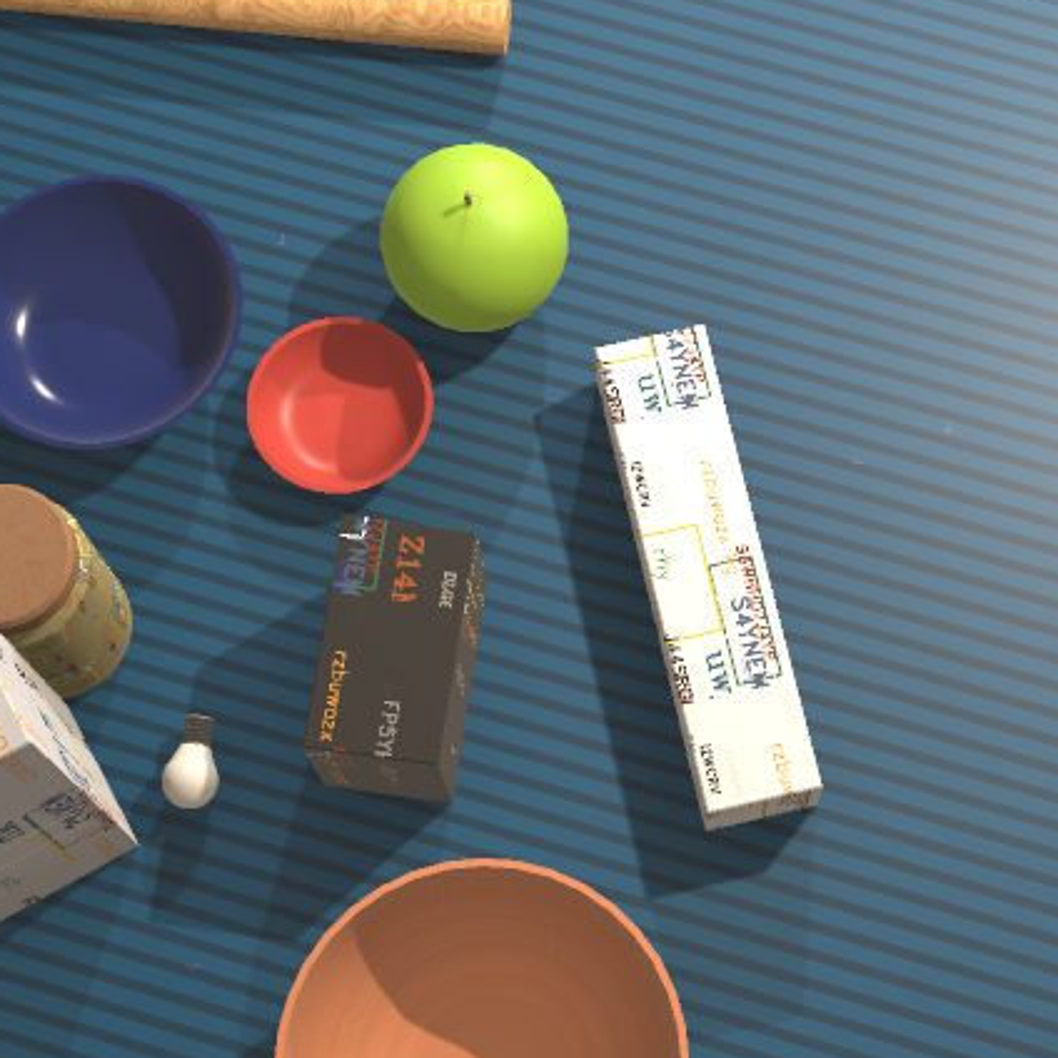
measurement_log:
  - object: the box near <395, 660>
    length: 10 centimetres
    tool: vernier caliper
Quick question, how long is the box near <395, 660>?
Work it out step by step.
Real span = 10.0 cm (from the question)
Answer: 10.0 cm
